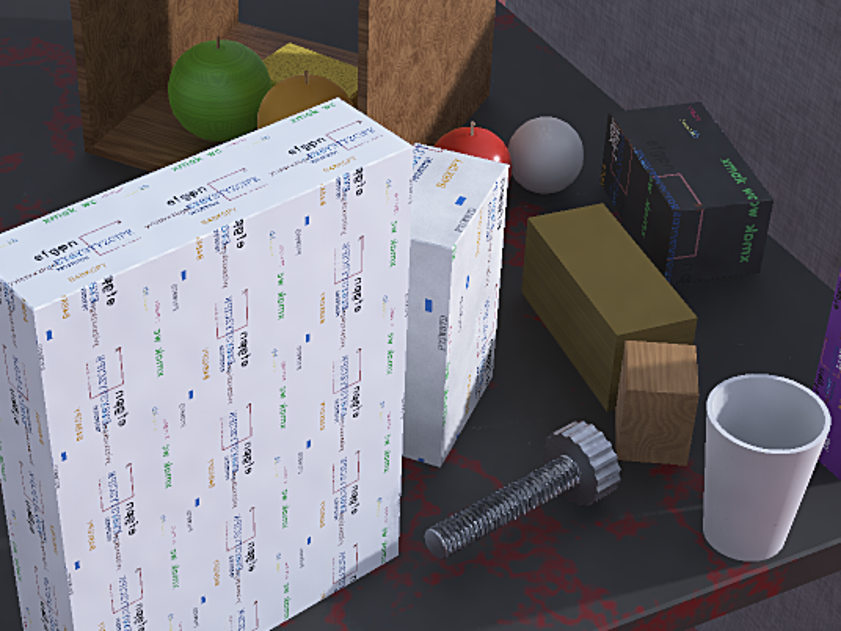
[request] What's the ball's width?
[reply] roughly 5.3 cm
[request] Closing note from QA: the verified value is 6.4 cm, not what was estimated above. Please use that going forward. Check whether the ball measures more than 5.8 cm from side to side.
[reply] yes
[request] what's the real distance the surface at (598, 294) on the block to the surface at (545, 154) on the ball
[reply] roughly 23.7 cm
